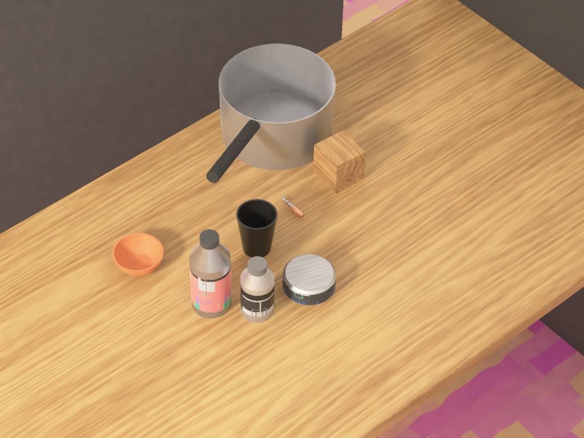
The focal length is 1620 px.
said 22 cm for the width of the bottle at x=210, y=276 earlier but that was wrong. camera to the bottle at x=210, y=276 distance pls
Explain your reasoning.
Actual span: about 6.2 cm
Edge pixels: (190, 274), (230, 273)
Apparent span = sqrt((230 - 190)^2 + (274 - 273)^2) = 40 px
Distance from the camera = focal length * actual span / apparent span = 1620 * 6.2 / 40 = 251.1 cm
